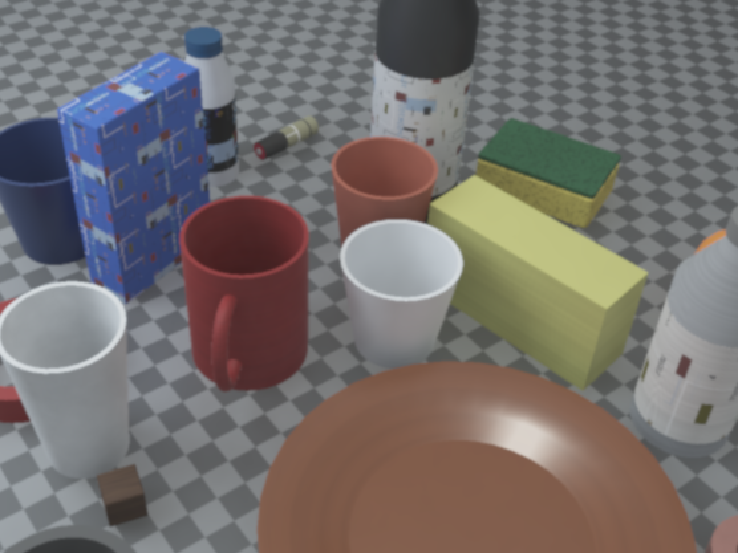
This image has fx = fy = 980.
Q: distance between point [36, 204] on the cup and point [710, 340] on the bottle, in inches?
18.8 inches
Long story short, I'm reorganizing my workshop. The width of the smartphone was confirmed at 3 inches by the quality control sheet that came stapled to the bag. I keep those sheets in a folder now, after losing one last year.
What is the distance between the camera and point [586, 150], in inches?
33.9 inches
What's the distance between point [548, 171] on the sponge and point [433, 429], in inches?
11 inches
